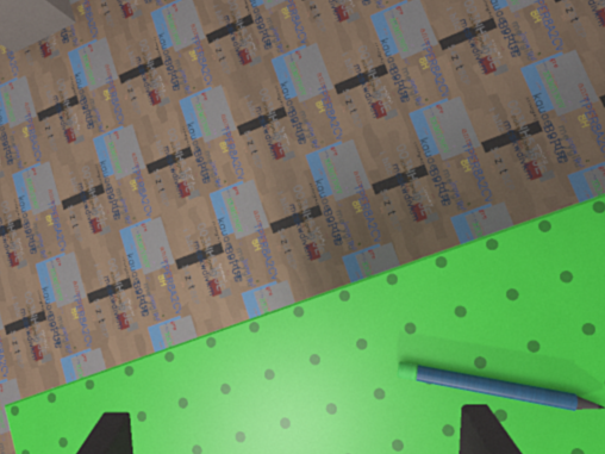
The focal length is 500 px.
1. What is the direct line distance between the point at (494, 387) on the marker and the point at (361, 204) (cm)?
Approximately 84.5 centimeters
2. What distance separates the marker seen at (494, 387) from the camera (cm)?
Approximately 33.6 centimeters
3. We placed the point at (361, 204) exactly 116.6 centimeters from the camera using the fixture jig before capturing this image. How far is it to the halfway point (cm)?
58.3 centimeters
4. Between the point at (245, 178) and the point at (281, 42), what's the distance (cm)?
Approximately 35 centimeters
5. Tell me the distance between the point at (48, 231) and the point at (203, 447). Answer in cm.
Approximately 113.4 centimeters
